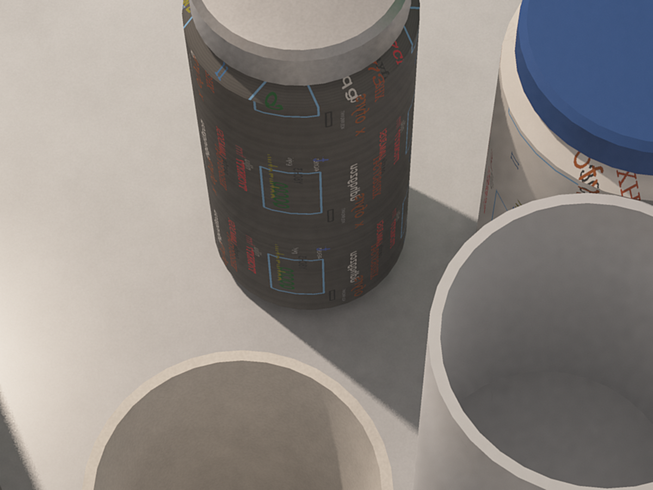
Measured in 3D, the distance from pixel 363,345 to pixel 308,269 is 3.9 centimeters.
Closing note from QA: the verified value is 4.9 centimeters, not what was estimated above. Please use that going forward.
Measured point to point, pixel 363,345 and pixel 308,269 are 4.9 centimeters apart.
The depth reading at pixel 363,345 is 66.9 centimeters.
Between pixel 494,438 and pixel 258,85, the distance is 18.6 centimeters.
